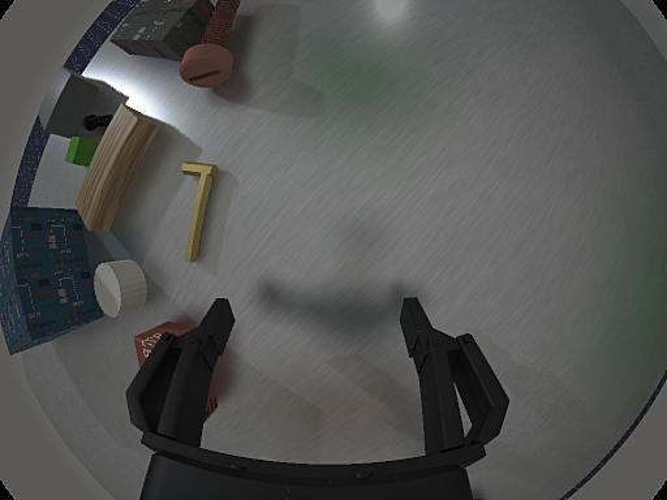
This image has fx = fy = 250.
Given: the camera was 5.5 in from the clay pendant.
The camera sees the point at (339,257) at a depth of 5.8 in.
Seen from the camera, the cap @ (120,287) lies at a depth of 5.3 in.
